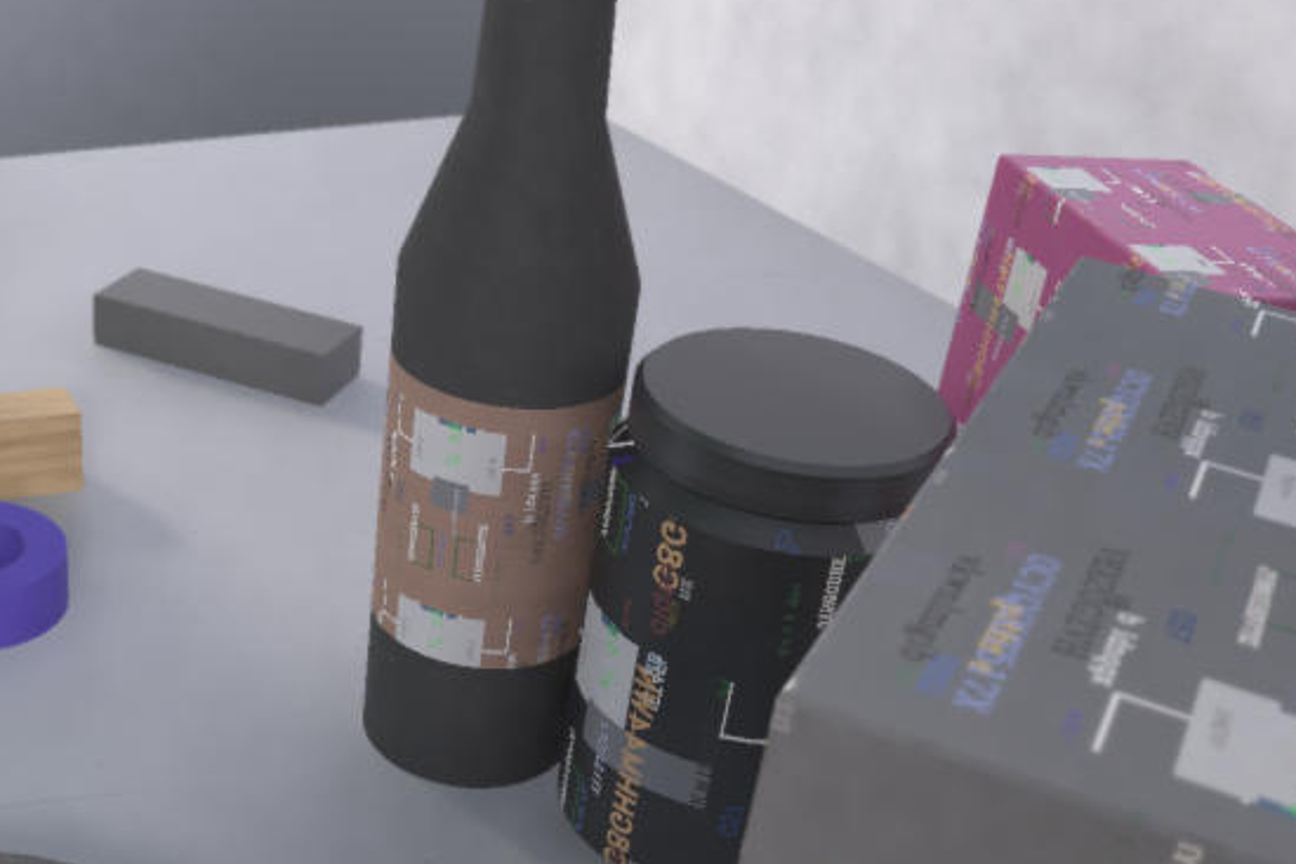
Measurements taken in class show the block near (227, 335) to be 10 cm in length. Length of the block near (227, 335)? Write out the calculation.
Physical size = 10.0 cm (from the question)
No estimate is needed, so the answer is 10.0 cm.
